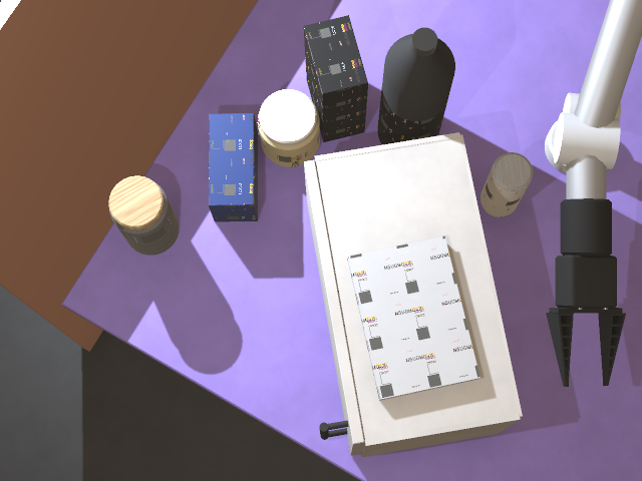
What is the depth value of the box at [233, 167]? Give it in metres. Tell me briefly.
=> The depth of the box at [233, 167] is 1.55 meters.
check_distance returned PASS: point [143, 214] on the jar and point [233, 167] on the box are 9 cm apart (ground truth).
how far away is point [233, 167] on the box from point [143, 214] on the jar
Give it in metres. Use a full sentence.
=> A straight line from point [143, 214] on the jar to point [233, 167] on the box would be 0.09 meters long.
